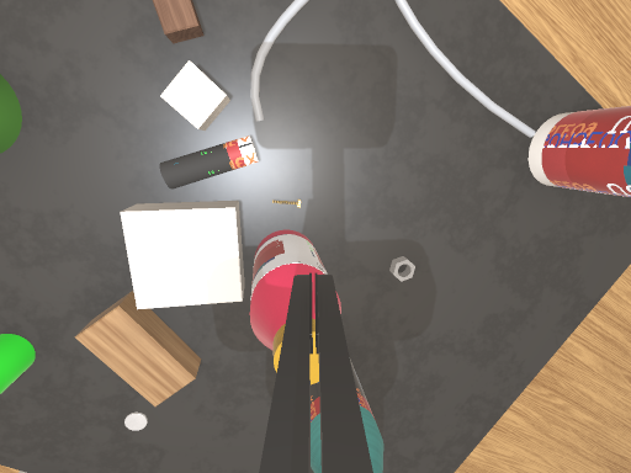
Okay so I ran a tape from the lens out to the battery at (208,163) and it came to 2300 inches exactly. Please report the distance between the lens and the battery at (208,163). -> Roughly 9.5 inches. The 2300 inches figure must have the wrong number or unit.
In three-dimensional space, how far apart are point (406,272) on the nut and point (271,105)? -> 7.5 inches
